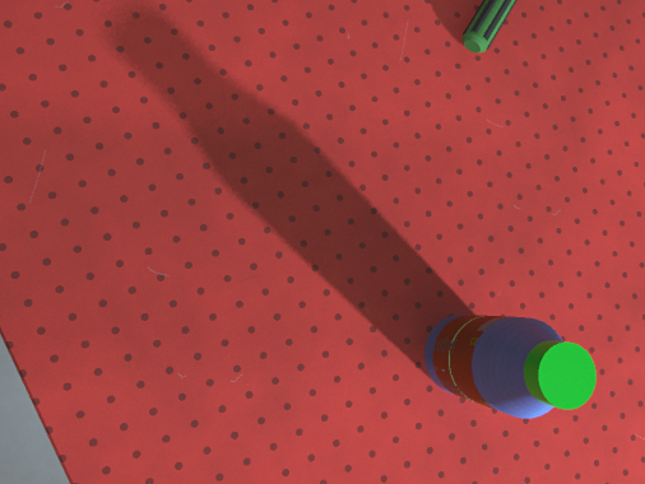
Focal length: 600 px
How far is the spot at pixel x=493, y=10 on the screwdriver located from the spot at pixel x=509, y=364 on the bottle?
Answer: Around 240 mm.
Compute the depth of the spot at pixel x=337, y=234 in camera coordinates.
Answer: About 375 mm.
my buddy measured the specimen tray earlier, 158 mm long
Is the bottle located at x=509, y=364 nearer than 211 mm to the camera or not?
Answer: no
